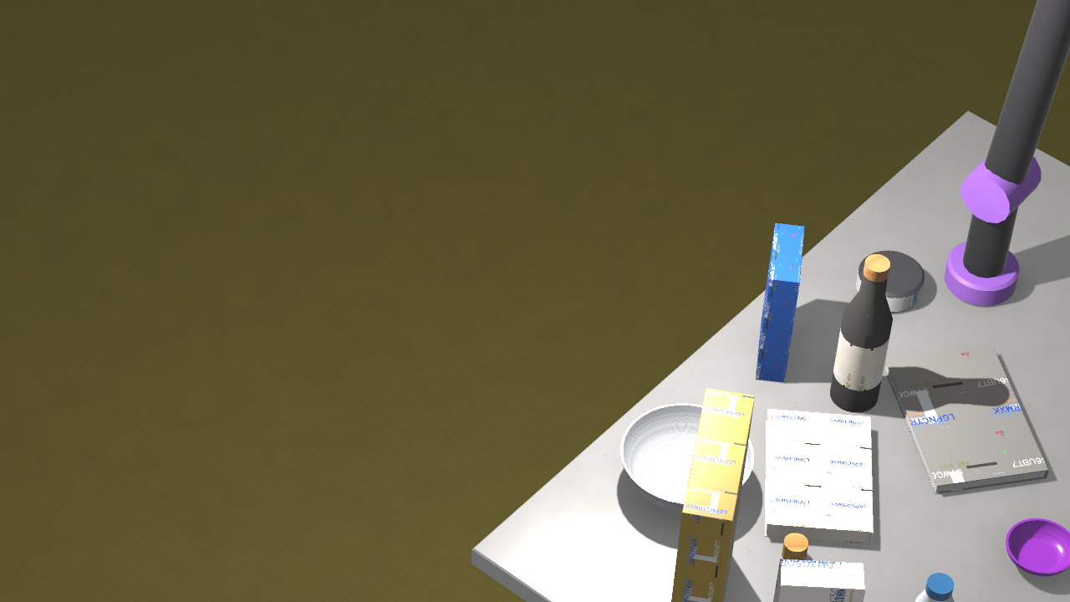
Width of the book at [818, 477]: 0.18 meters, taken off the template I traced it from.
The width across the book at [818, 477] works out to 0.18 meters.
